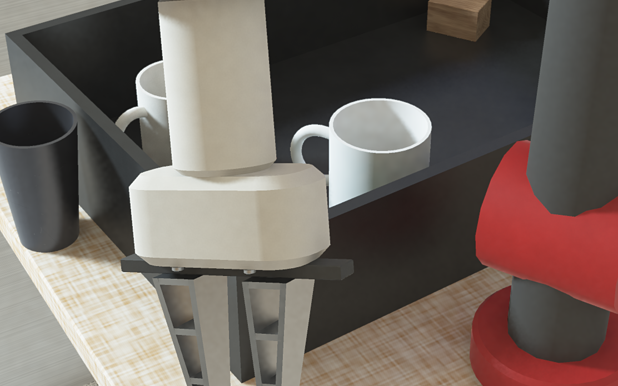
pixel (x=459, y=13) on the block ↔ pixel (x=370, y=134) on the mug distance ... 0.297 meters
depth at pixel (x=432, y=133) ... 1.207 meters
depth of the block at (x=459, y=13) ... 1.347 meters
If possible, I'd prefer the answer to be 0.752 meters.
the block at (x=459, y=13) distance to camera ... 1.347 meters
